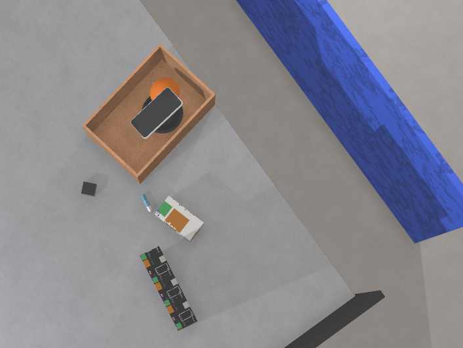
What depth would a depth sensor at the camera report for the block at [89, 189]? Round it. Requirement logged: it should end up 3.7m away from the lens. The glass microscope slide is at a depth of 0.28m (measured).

3.6m

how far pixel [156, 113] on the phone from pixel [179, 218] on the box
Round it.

0.3m

